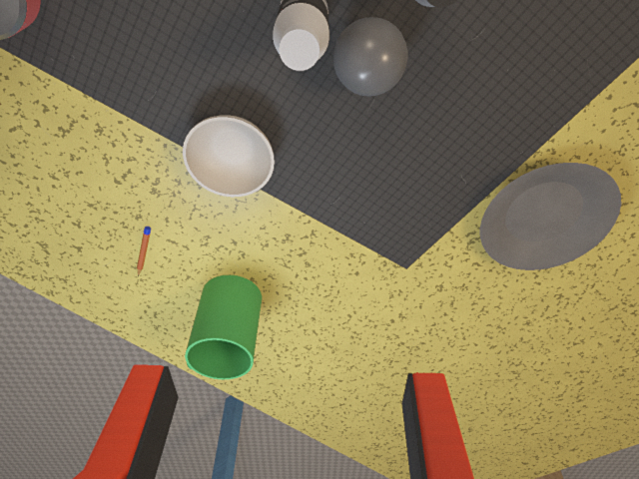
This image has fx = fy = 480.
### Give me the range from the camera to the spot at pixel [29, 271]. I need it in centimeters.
65

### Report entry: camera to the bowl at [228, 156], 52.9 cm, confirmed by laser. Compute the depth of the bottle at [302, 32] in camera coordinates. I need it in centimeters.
34.7

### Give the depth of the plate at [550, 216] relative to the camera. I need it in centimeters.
57.9

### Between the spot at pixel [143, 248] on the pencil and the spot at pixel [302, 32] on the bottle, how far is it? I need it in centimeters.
37.8

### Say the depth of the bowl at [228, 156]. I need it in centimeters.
52.9

